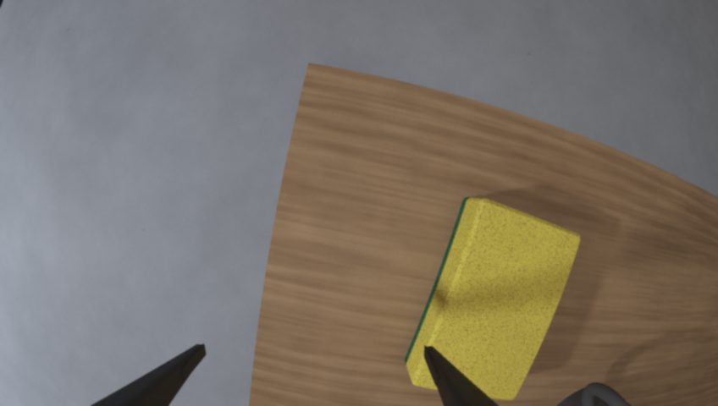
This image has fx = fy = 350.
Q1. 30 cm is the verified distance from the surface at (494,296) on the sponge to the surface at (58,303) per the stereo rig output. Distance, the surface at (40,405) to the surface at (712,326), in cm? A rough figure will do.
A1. Approximately 67 cm

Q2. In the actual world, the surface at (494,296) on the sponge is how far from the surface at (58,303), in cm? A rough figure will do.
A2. 30 cm

